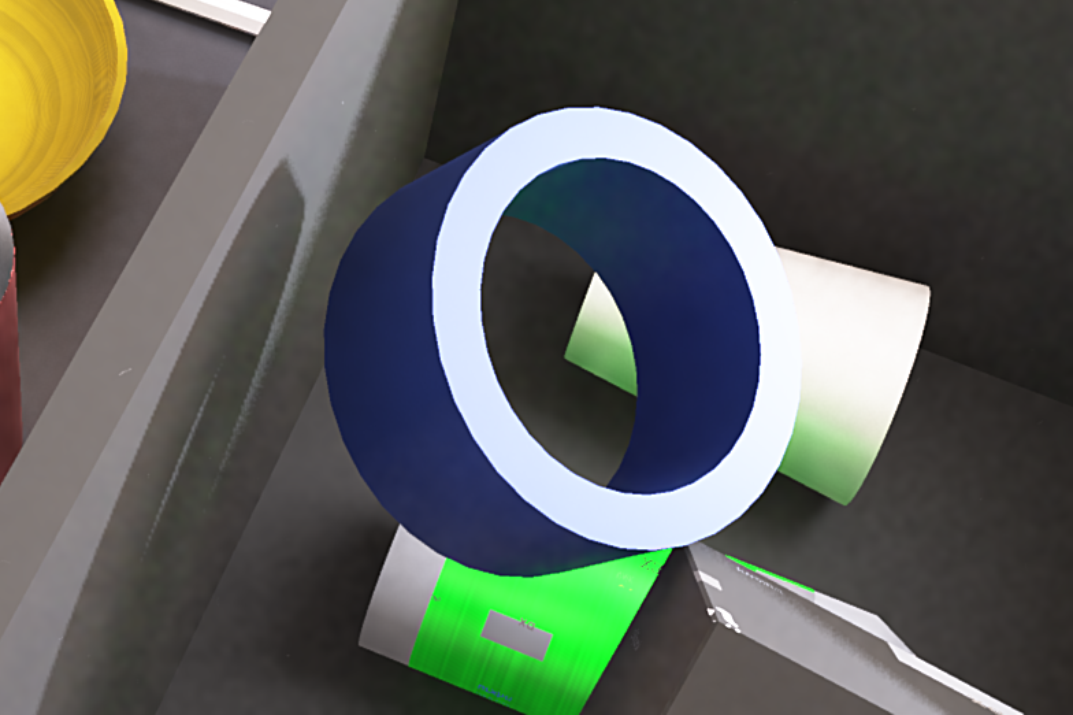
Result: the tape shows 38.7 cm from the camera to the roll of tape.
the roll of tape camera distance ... 38.7 cm.
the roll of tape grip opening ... 8.1 cm.
